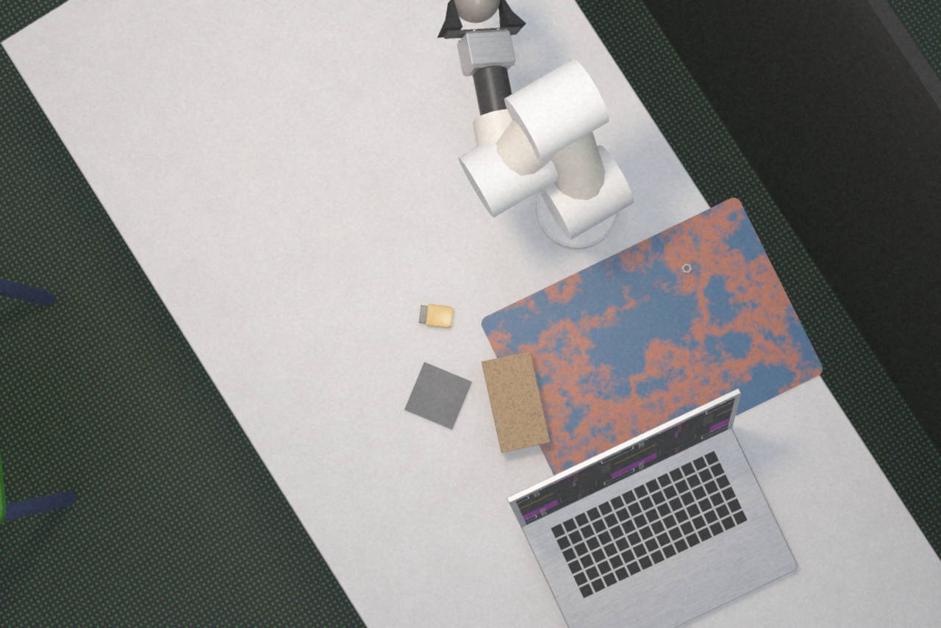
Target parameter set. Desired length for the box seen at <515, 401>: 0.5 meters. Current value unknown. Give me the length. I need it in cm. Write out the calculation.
Depth ≈ 213.1 cm
Edges: (505, 356), (525, 447)
Apparent size = sqrt((525 - 505)^2 + (447 - 356)^2) = 93 px
Focal length ≈ 1480 px
True size = depth * apparent size / focal length = 213.1 * 93 / 1480 = 13.4 cm
